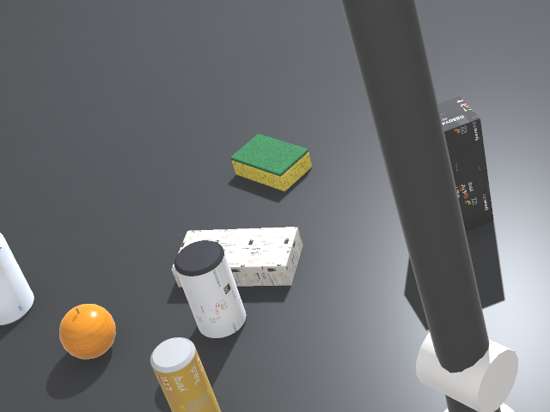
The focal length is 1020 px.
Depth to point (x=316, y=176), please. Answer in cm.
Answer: 158
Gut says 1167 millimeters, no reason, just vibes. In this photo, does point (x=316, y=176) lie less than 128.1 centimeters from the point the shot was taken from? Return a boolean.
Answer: false
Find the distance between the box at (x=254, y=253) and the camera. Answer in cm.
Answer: 141.1
